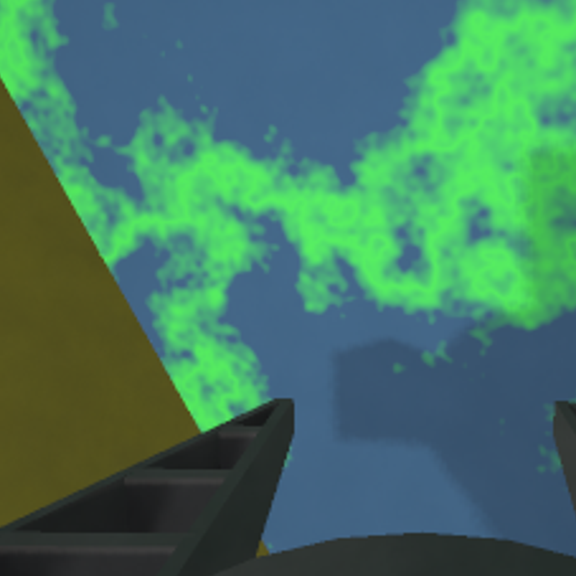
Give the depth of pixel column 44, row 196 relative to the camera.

~62.2 cm

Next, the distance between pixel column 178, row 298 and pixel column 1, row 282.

~40 cm

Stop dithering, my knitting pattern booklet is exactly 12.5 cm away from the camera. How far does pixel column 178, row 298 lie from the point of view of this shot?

~21.4 cm

